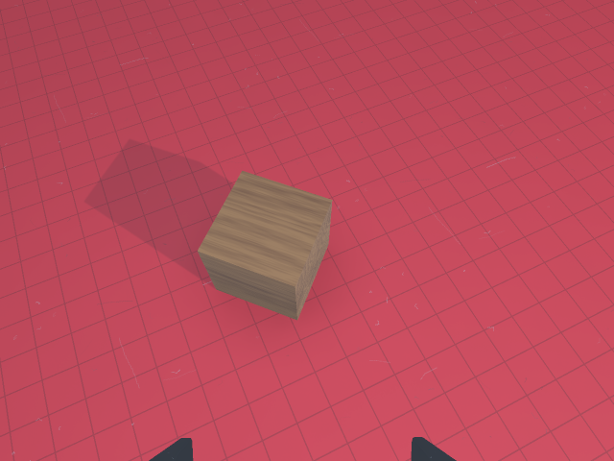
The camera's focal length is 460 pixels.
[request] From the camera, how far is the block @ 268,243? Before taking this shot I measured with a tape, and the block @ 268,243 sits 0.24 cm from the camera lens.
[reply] 0.24 cm can't be right. It looks like about 0.24 m.
